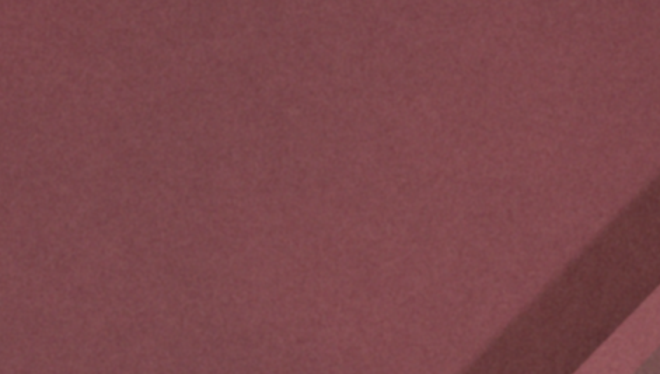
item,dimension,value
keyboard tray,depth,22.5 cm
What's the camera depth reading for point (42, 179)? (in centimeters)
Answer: 63.1 cm
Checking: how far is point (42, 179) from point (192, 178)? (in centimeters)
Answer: 2.6 cm
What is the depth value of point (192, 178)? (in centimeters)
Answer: 63.1 cm
